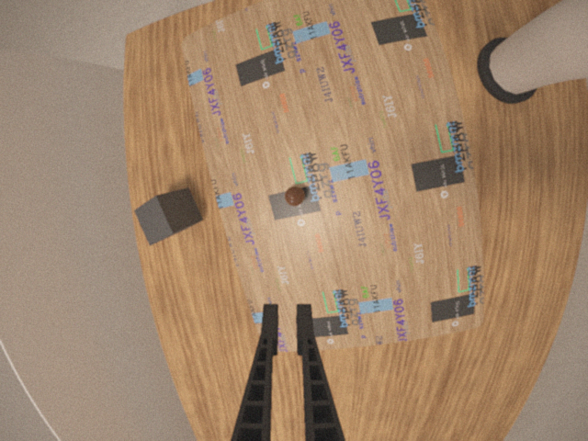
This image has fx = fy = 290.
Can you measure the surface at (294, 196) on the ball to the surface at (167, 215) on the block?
175 mm.
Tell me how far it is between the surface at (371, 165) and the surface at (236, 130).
195 mm.
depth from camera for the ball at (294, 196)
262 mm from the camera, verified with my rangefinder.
262 mm.
